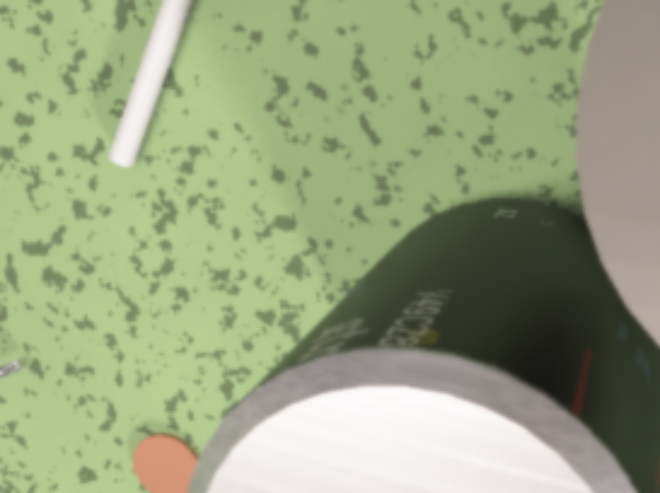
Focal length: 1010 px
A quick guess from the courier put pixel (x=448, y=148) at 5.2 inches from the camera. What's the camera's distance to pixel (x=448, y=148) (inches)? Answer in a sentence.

Pixel (x=448, y=148) sits 9.4 inches from the camera.

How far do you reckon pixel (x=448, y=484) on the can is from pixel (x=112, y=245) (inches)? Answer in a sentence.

A straight line from pixel (x=448, y=484) on the can to pixel (x=112, y=245) would be 6.2 inches long.

